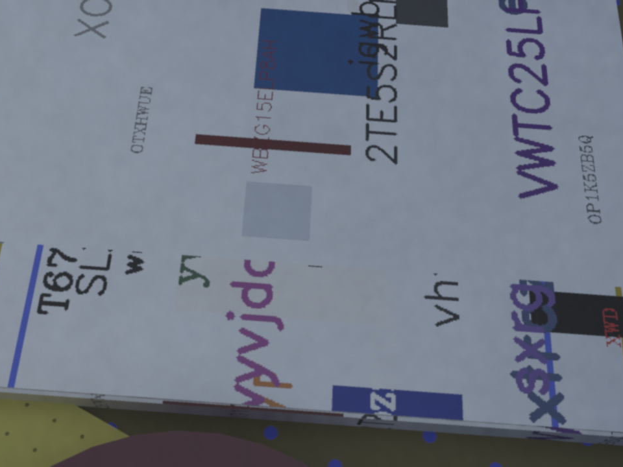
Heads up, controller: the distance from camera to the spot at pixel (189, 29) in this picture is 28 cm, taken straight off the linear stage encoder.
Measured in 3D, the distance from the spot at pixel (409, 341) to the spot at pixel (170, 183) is 8.7 cm.
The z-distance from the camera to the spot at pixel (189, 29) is 28 cm.
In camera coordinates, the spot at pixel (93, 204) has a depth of 24.8 cm.
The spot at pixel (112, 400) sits 22.4 cm from the camera.
